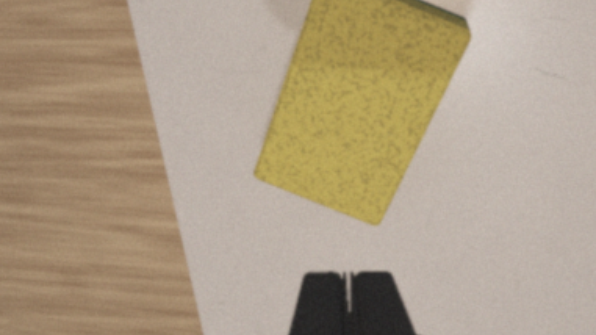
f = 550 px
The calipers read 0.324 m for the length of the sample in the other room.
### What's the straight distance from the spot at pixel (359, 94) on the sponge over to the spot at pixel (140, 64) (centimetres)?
Around 10.7 cm, point to point.

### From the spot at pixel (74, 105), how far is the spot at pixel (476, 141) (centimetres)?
~19.1 cm

